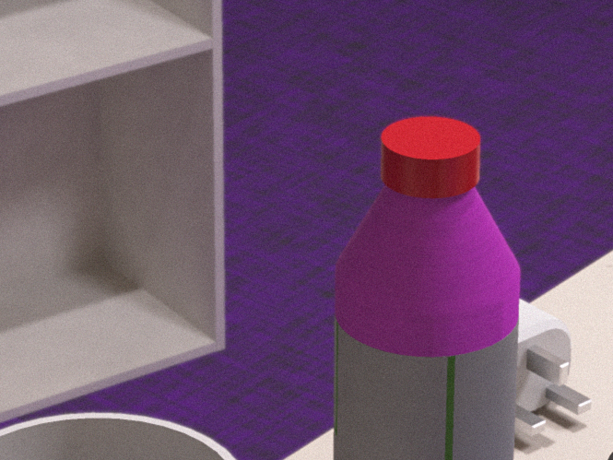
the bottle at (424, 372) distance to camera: 101 cm
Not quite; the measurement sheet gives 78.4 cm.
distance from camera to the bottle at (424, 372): 78.4 cm
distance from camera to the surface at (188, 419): 190.8 cm
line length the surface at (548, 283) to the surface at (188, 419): 27.4 cm
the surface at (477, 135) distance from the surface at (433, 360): 5.4 cm
